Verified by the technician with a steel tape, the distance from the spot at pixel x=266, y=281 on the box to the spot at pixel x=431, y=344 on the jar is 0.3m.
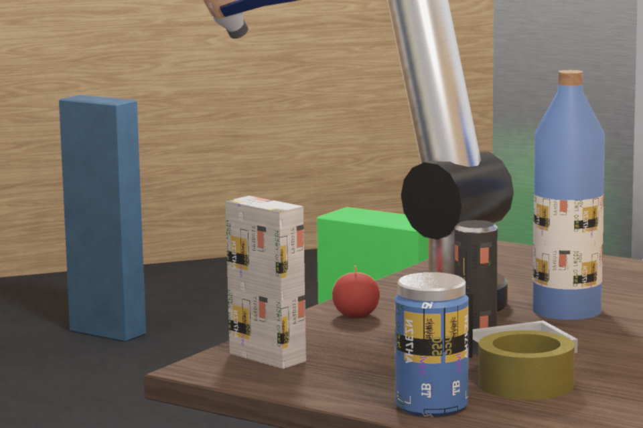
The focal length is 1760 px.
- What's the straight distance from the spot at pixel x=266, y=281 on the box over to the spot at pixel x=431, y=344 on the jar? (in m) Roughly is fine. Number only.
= 0.3
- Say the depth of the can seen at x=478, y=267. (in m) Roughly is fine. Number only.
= 2.4
